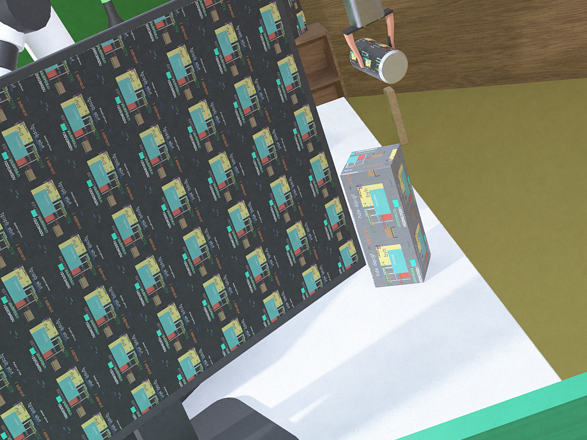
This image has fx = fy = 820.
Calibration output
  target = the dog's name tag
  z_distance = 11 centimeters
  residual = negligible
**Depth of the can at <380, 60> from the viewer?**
157 centimeters or so.

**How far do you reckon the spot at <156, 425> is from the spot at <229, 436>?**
Approximately 10.4 centimeters.

